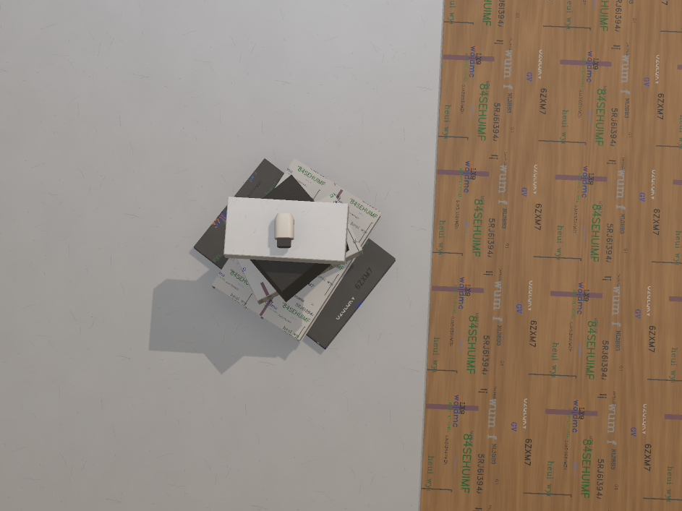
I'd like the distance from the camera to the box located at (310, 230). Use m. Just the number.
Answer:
3.99
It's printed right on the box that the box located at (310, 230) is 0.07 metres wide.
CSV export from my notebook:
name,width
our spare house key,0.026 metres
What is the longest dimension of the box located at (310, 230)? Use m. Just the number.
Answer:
0.14
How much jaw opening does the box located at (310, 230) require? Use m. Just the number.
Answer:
0.07
